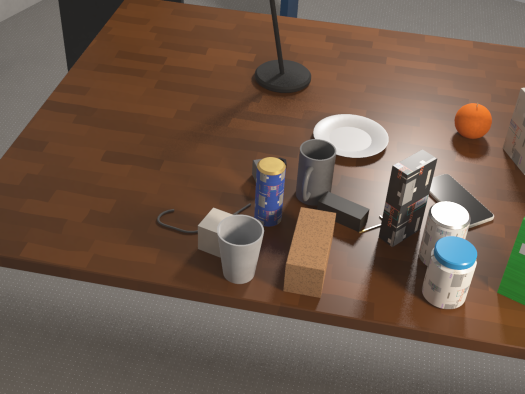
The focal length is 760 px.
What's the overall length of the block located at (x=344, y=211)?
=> 10 cm.
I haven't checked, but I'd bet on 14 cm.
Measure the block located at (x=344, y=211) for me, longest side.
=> 10 cm.
